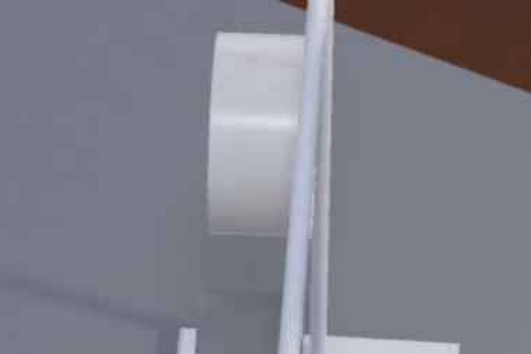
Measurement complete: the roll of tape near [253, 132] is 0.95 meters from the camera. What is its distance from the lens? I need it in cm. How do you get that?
Depth ≈ 95.0 cm, as given
There's nothing to calculate: the depth is 95.0 cm.
